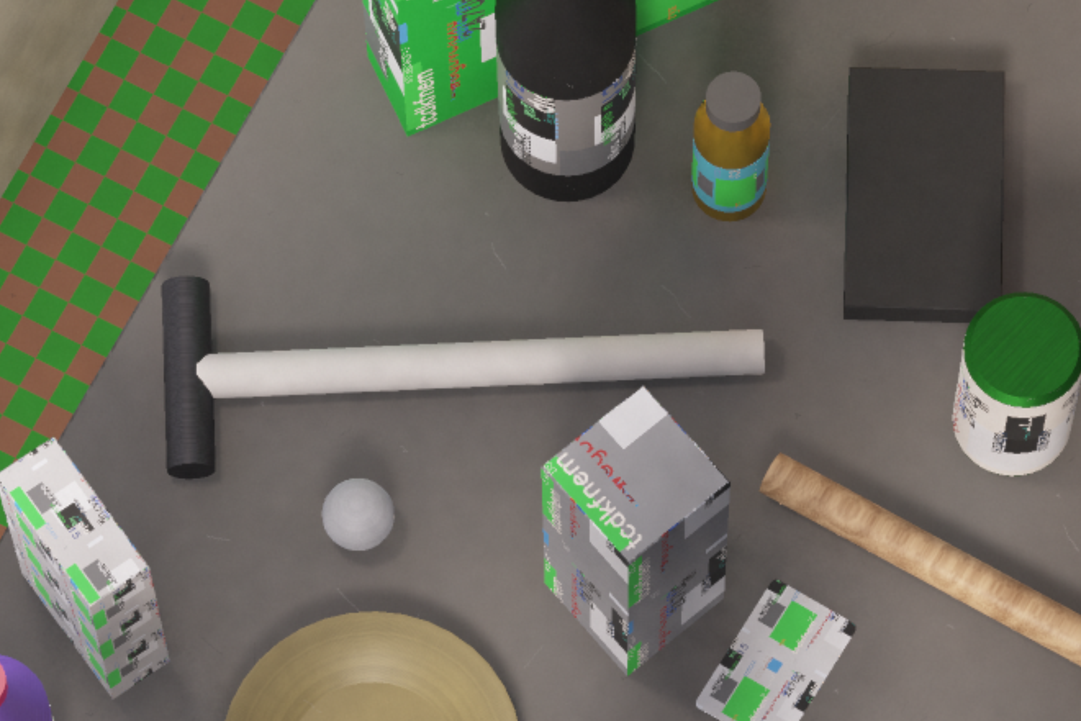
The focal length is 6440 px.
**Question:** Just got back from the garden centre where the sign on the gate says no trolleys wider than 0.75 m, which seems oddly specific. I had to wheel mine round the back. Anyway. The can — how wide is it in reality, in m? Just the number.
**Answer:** 0.06

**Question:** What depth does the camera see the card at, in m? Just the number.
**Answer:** 3.53

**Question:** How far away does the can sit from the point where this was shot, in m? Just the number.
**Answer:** 3.46

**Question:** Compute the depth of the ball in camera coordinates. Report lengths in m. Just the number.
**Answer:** 3.52

